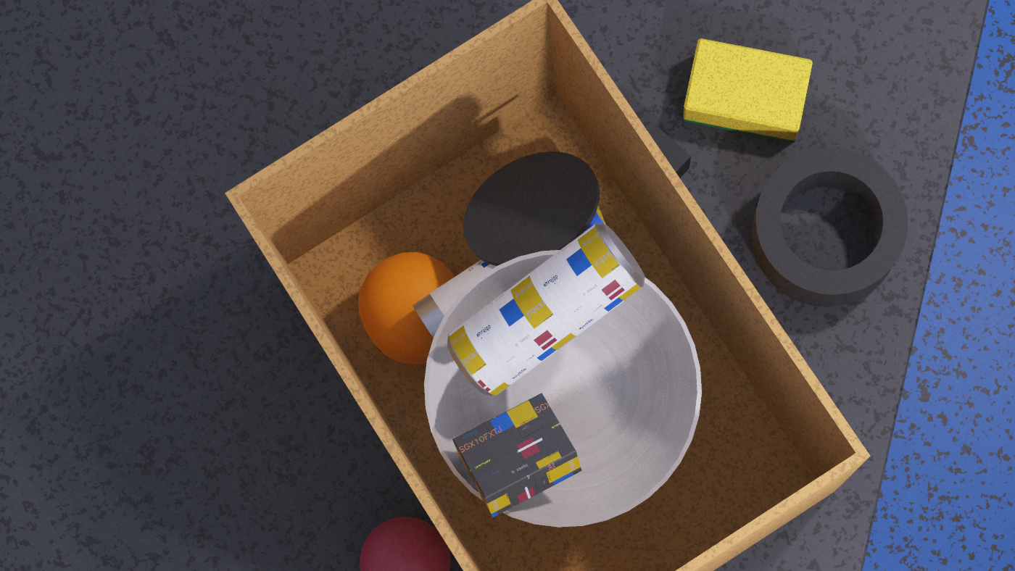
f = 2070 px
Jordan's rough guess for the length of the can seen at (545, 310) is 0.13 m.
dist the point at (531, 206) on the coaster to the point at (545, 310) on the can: 0.13 m
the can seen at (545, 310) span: 0.14 m
